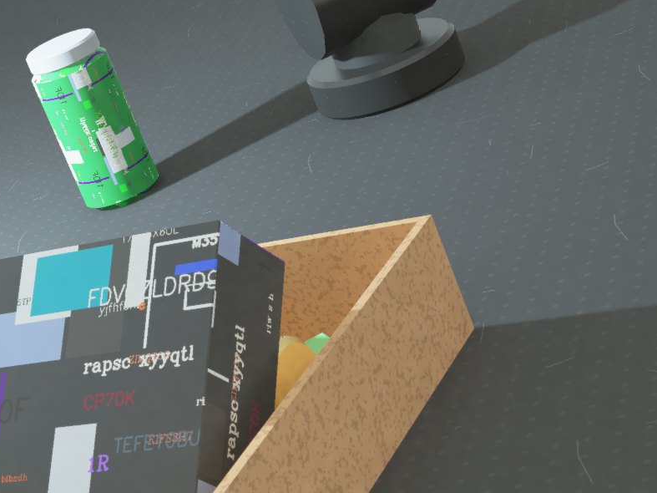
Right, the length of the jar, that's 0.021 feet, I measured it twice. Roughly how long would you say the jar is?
Roughly 0.5 feet. The 0.021 feet figure must have the wrong number or unit.

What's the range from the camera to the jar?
5 feet

